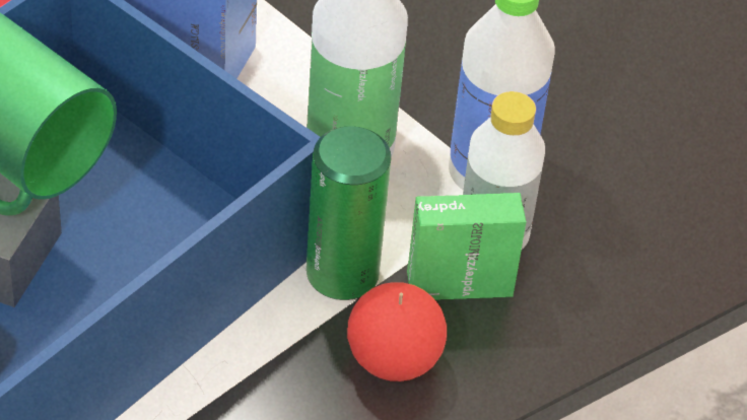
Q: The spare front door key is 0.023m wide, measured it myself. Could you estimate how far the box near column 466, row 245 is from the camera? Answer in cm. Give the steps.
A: True size: about 7.7 cm
Edges: (410, 248), (521, 244)
Apparent size = sqrt((521 - 410)^2 + (248 - 244)^2) = 111 px
Focal length: about 2010 px
Depth = focal length * true size / apparent size = 2010 * 7.7 / 111 = 139.4 cm
